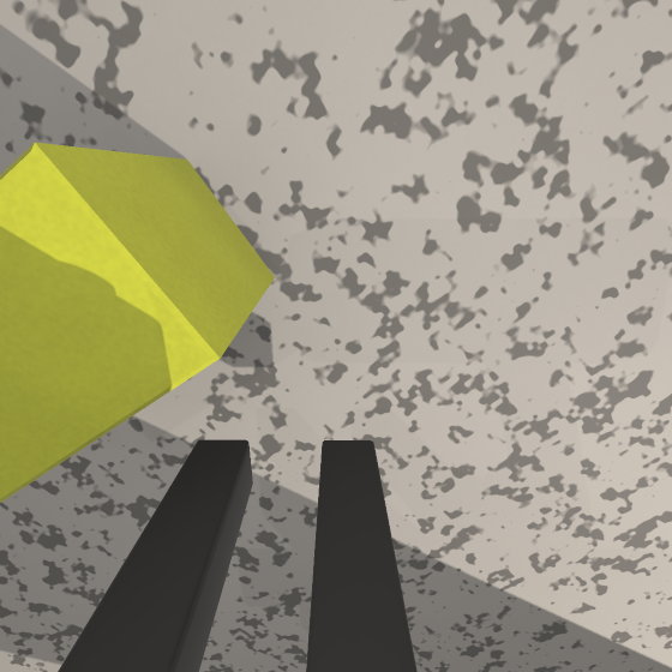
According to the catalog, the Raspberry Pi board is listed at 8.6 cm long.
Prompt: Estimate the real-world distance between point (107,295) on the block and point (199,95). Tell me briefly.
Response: Somewhere around 4.9 cm.

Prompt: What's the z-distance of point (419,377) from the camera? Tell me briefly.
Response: Approximately 9.3 cm.

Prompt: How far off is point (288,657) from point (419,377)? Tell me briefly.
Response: 11.2 cm

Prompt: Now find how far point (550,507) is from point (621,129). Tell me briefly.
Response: It's about 9.1 cm.

